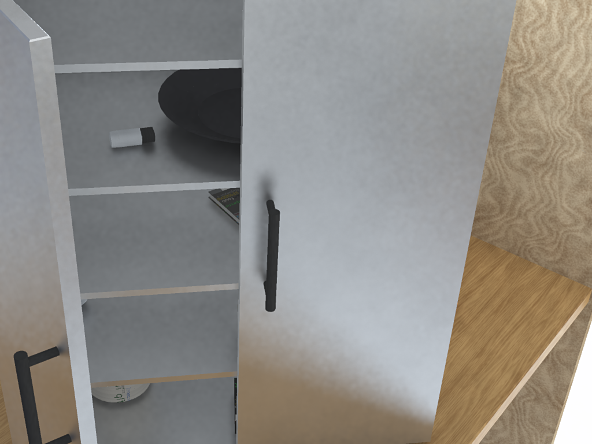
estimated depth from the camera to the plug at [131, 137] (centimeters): 98.4
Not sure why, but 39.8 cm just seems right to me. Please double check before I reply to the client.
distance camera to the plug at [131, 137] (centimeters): 98.4
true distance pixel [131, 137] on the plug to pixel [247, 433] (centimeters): 40.2
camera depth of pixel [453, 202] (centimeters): 99
